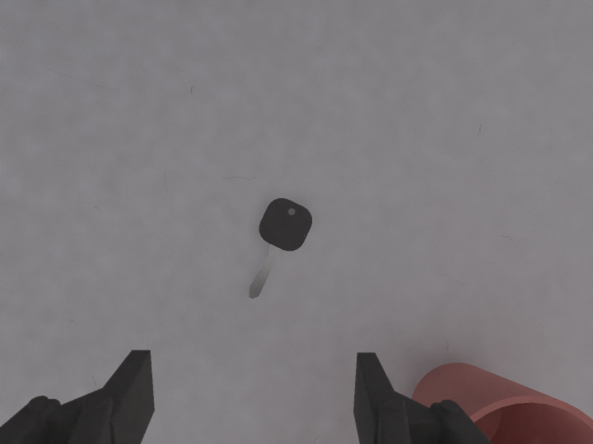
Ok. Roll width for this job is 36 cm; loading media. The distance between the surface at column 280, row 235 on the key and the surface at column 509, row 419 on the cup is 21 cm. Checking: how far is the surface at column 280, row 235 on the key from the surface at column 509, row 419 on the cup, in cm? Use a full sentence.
A string stretched from the surface at column 280, row 235 on the key to the surface at column 509, row 419 on the cup would measure 21 cm.

